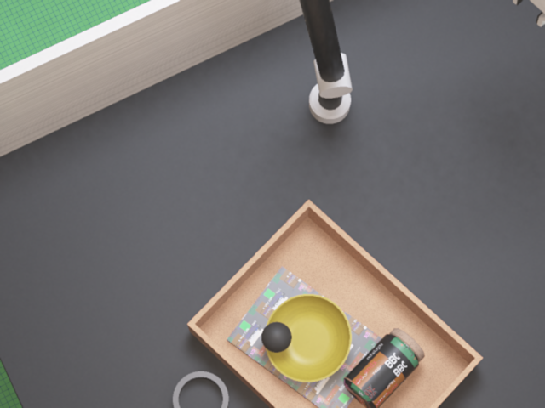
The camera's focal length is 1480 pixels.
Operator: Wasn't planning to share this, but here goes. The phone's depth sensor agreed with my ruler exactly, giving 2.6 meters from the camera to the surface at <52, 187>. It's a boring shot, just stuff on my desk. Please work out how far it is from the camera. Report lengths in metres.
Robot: 2.6
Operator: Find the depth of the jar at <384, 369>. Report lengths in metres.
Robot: 2.43
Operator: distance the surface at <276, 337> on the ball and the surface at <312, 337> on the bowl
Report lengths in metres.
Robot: 0.09
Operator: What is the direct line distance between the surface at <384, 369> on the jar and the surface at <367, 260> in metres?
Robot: 0.19
